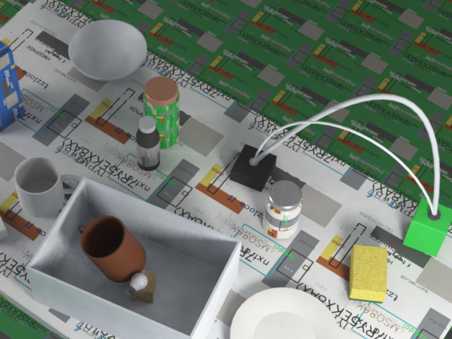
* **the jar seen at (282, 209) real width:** 0.06 m.
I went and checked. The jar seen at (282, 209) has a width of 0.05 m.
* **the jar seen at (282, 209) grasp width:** 0.05 m.
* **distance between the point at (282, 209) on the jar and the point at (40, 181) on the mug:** 0.38 m.
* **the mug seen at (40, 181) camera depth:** 1.52 m.
